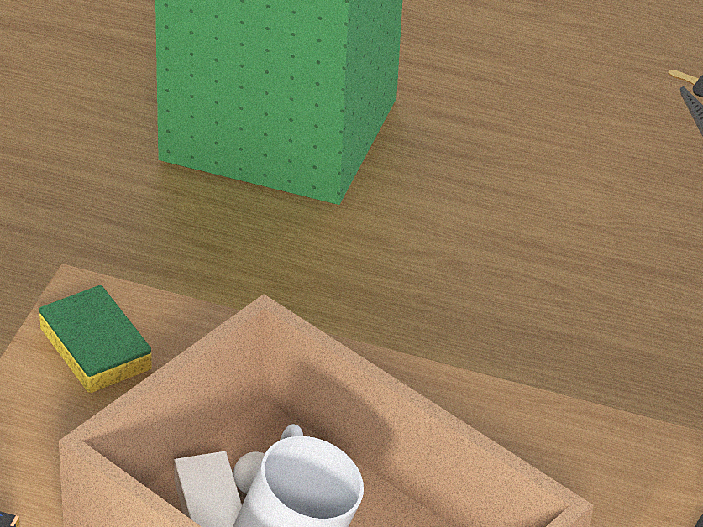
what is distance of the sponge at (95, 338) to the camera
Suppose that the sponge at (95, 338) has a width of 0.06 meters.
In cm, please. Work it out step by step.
True size = 6.0 cm (as stated)
Edges: (64, 361), (125, 315)
Size in the image = sqrt((125 - 64)**2 + (361 - 315)**2) = 76 px
Focal length ~ 2470 px
Depth = focal length * true size / size in the image = 2470 * 6.0 / 76 = 195.0 cm
